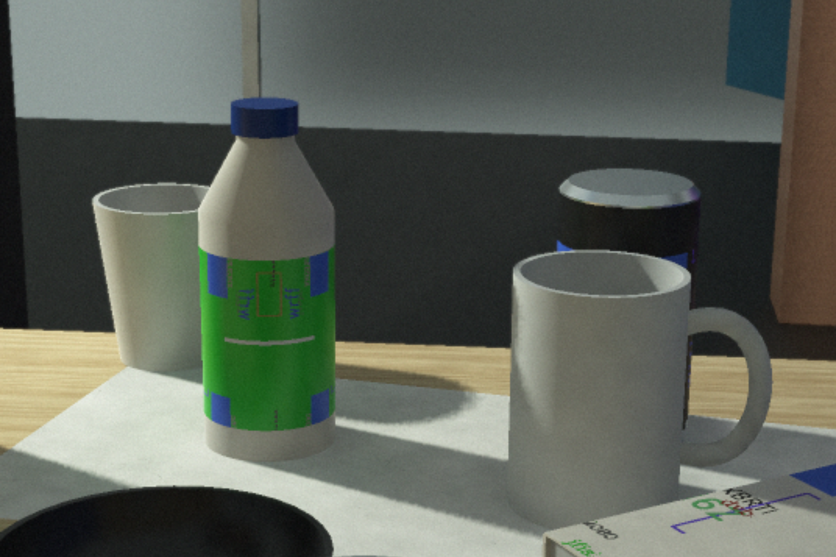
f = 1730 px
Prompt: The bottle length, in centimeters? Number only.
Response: 16.4

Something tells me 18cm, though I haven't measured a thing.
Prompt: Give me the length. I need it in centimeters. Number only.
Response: 16.4

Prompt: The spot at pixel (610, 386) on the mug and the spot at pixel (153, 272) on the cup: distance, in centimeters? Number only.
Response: 29.2

